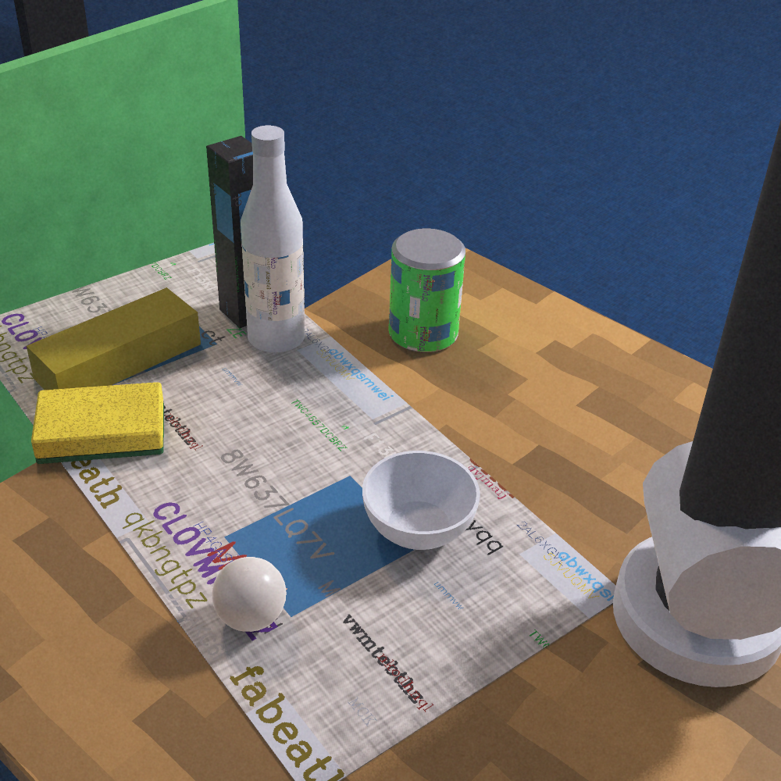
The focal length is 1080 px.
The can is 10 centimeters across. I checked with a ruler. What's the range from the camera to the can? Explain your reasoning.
Actual size ≈ 10.0 cm, as given
Edges: (390, 289), (461, 292)
Size in the image = √((461 − 390)² + (292 − 289)²) = 71 px
Distance = focal length × actual size / size in the image = 1080 × 10.0 / 71 = 152.1 cm
